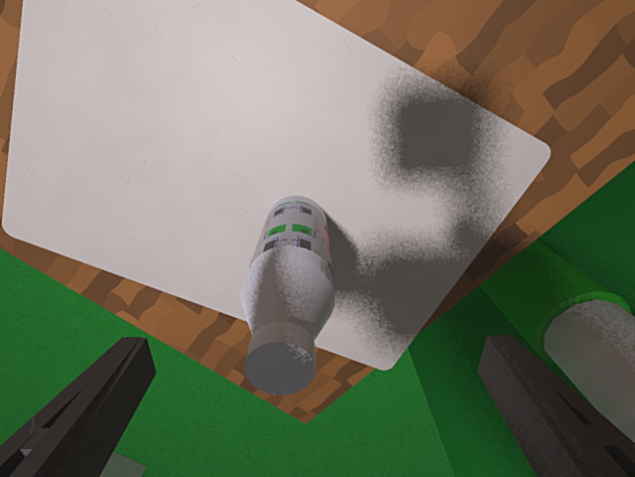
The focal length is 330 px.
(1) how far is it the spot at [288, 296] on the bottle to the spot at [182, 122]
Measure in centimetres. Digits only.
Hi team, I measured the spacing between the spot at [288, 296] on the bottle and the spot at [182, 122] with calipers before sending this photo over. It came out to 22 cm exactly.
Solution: 22
